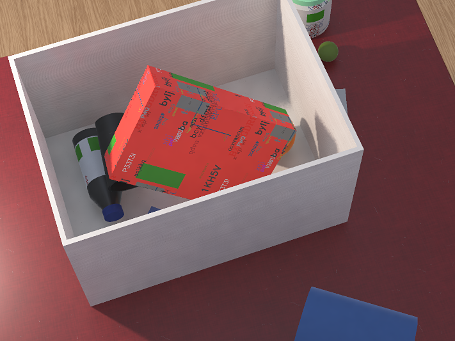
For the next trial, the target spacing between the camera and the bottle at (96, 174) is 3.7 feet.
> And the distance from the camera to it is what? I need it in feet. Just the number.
4.4
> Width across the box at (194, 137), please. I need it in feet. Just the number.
0.8
